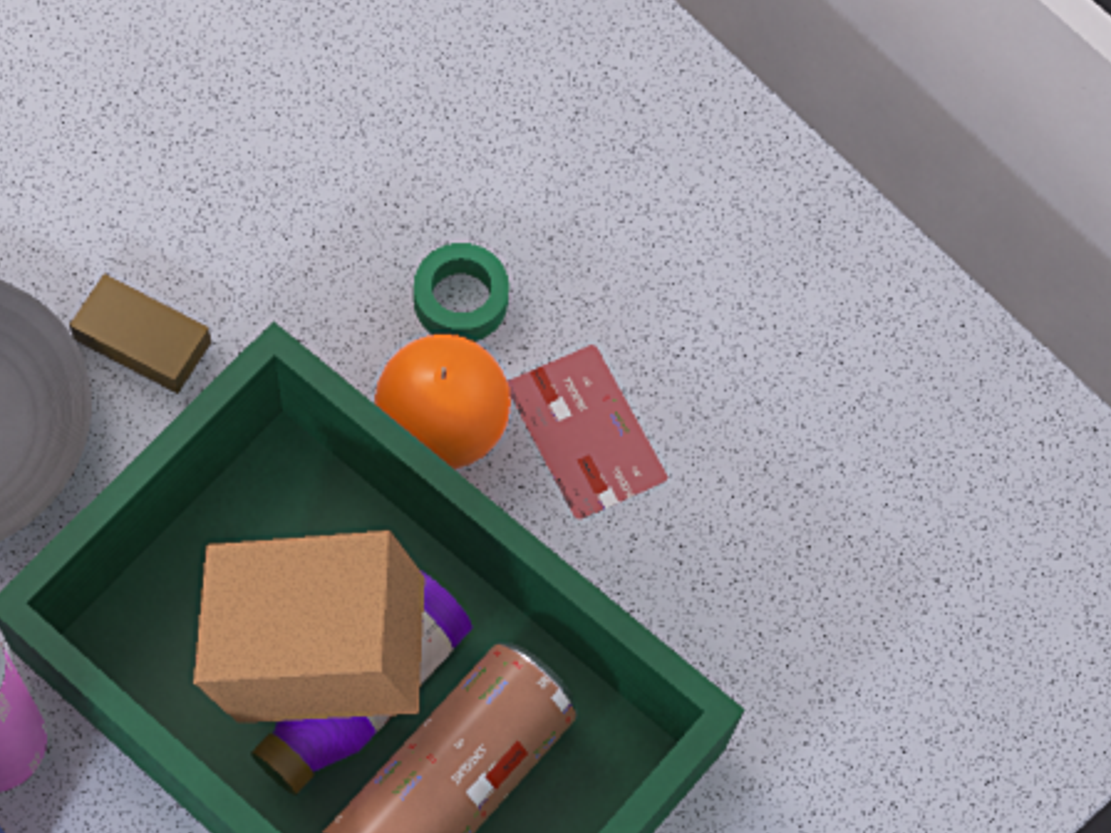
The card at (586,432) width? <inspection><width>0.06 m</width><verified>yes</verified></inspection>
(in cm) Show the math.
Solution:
Actual size = 6.0 cm (as stated)
So the width is 6.0 cm.
